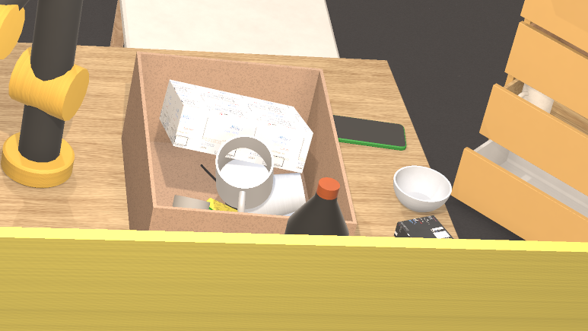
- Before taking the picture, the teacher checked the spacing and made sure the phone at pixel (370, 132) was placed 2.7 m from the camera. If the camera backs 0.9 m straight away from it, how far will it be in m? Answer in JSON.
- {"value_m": 3.6}
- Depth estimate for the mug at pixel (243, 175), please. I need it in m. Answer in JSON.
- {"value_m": 2.44}
